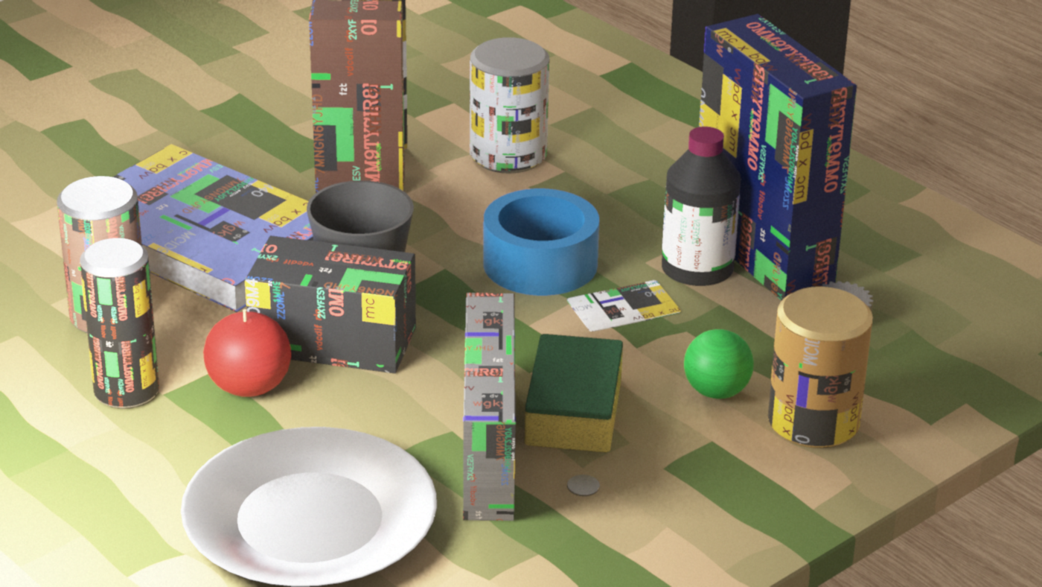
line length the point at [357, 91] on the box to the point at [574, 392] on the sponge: 0.42 meters.
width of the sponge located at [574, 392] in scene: 0.07 meters.
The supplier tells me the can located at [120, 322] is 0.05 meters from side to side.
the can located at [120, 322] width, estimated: 0.05 meters.
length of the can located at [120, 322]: 0.13 meters.
